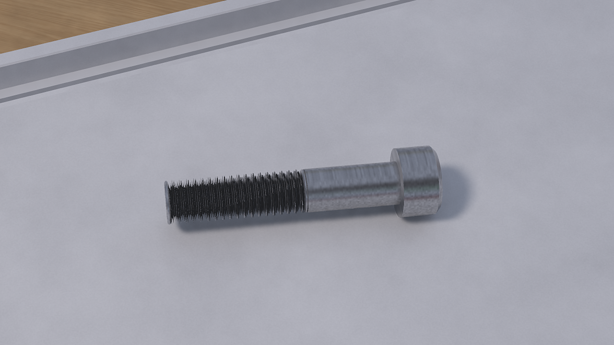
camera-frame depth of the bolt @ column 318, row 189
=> About 22.3 in.
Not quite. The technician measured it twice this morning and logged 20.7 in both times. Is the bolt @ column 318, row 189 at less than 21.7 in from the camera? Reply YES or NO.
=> YES.
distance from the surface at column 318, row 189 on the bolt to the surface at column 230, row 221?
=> About 1.6 in.
